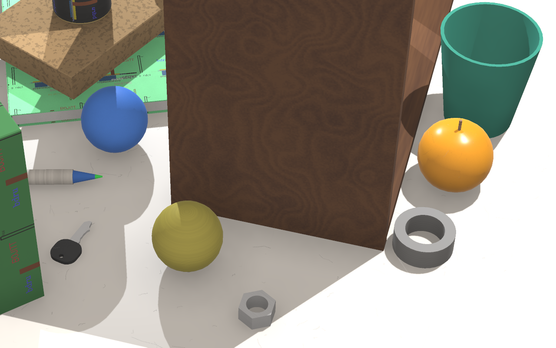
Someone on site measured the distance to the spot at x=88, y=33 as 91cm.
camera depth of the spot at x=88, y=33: 91cm.
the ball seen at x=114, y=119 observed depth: 84.5cm.
